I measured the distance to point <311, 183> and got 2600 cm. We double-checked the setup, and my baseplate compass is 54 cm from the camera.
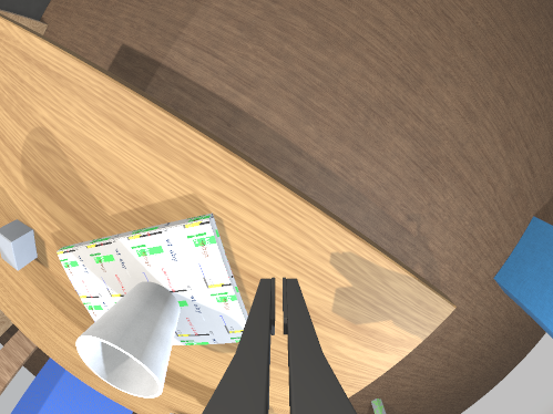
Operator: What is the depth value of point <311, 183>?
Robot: That 2600 cm doesn't fit this picture. I'd estimate 99.5 cm.
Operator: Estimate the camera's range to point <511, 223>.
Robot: 107.3 cm
